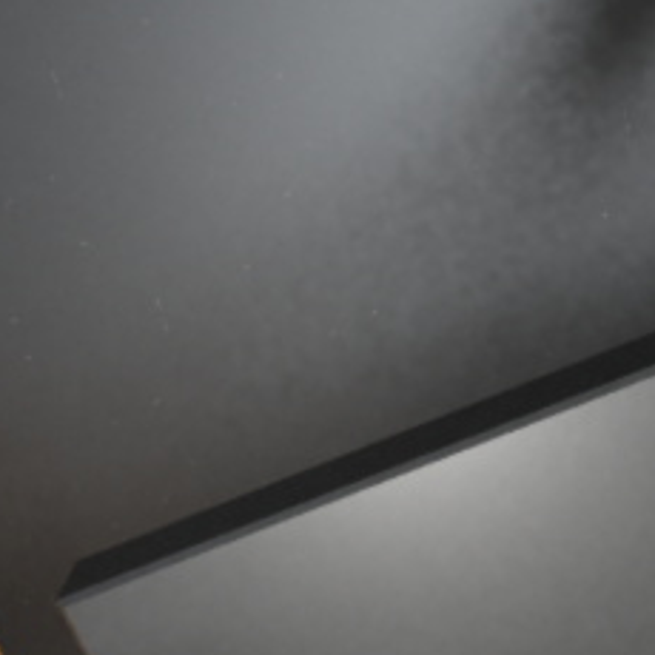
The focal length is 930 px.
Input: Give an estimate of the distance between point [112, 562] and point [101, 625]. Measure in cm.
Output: around 1.9 centimetres
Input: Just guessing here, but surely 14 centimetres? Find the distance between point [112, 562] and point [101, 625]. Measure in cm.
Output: around 1.9 centimetres
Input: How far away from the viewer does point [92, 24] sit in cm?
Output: around 82.2 centimetres
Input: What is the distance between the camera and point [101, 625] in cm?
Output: around 23.9 centimetres
